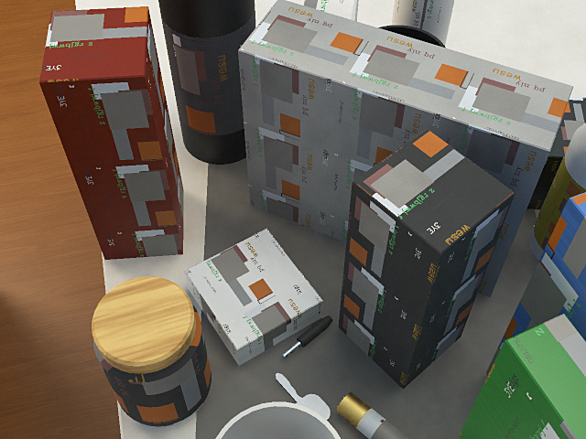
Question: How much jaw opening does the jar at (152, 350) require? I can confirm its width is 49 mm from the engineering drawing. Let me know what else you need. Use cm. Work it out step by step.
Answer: Real span: about 4.9 cm, as given
No estimate is needed, so the answer is 4.9 cm.
